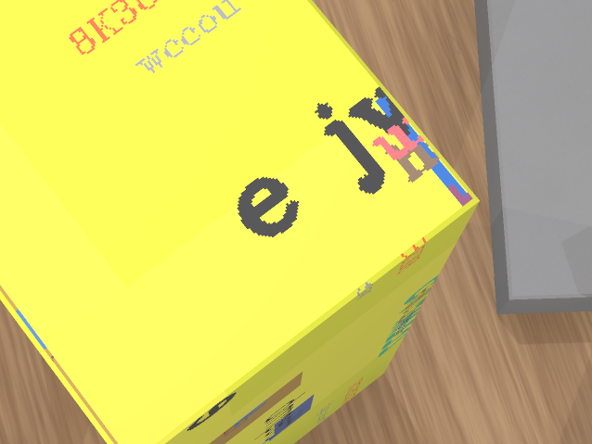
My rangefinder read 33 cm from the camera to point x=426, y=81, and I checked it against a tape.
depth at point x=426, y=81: 33 cm
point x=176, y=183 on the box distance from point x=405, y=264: 2.7 cm
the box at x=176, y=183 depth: 17.4 cm
